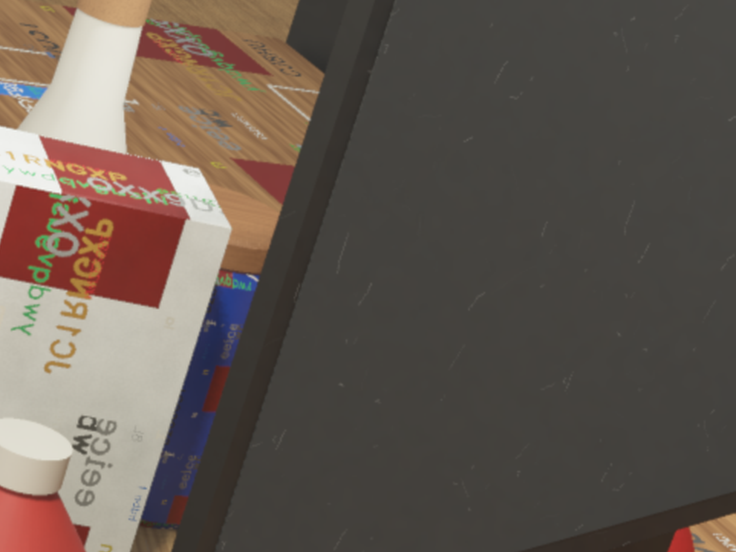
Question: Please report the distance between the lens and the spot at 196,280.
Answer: Roughly 113 centimeters

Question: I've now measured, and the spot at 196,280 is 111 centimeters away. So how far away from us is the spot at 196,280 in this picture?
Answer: 111 centimeters

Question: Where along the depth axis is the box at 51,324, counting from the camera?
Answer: Roughly 110 centimeters

